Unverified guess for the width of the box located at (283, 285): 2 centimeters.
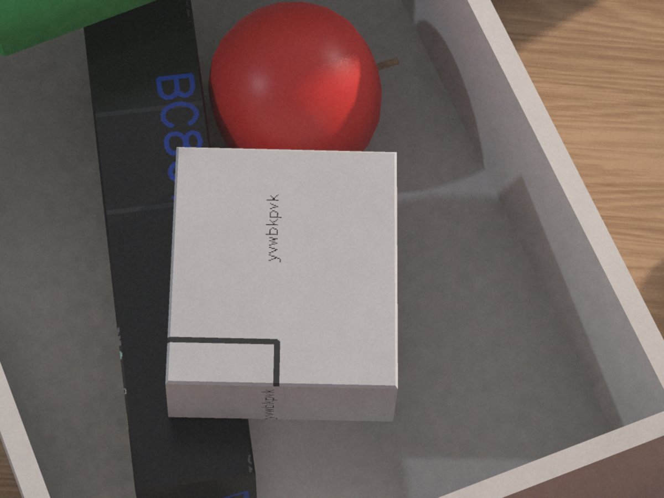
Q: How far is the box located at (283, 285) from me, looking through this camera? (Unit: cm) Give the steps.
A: Physical size ≈ 7.1 cm
Edge pixels: (170, 282), (396, 286)
Size in the image = √((396 − 170)² + (286 − 282)²) = 226 px
Focal length ≈ 2210 px
Depth = focal length × physical size / size in the image = 2210 × 7.1 / 226 = 69.4 cm
